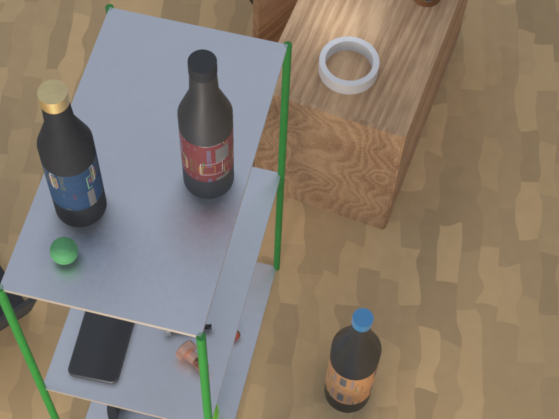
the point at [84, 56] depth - 7.4 ft
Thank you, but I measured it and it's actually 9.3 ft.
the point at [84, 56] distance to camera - 9.3 ft
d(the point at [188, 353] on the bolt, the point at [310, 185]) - 2.2 ft
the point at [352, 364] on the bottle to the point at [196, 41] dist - 2.3 ft
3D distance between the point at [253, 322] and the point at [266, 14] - 2.3 ft
